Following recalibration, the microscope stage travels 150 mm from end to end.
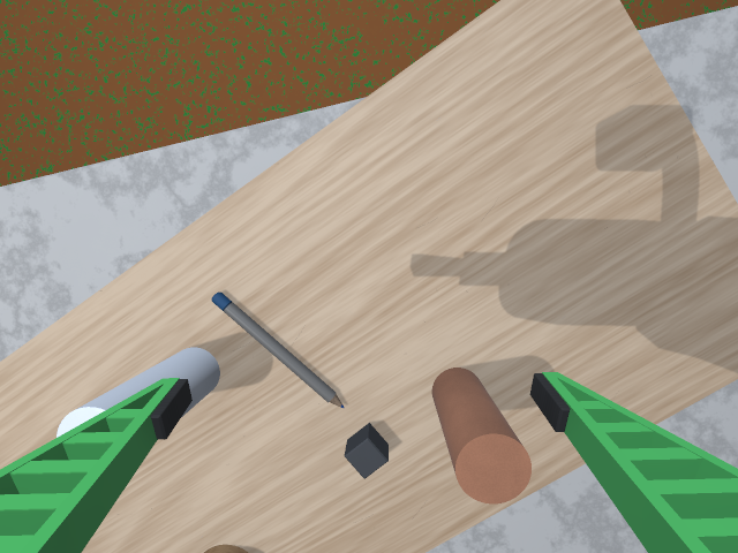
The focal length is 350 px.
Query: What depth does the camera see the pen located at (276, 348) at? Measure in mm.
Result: Roughly 238 mm.
